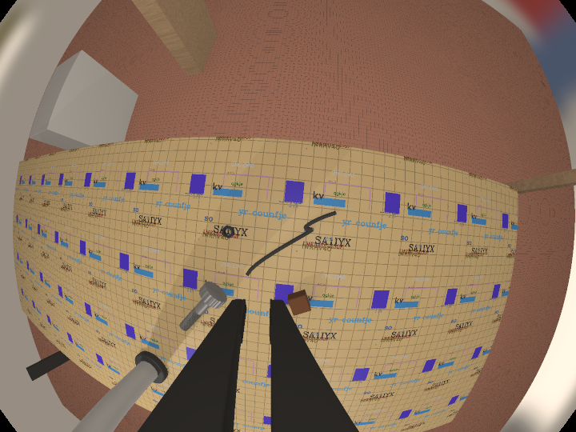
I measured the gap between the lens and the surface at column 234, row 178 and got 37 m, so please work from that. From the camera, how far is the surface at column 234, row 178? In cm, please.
It looks closer to 36.7 centimeters, so I'd double-check that 37 m.
